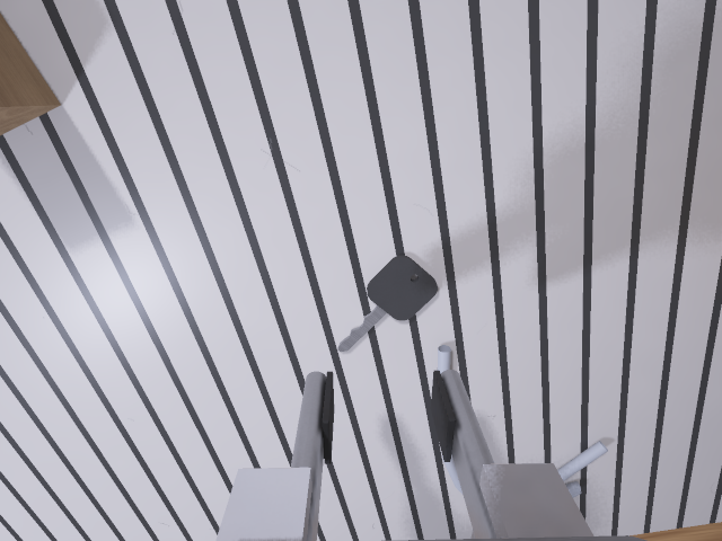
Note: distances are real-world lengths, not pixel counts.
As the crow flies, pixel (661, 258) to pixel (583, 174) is 60 mm.
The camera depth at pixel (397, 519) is 257 mm.
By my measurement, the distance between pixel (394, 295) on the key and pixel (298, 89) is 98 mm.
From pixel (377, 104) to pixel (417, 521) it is 253 mm.
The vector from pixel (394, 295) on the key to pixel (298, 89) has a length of 98 mm.
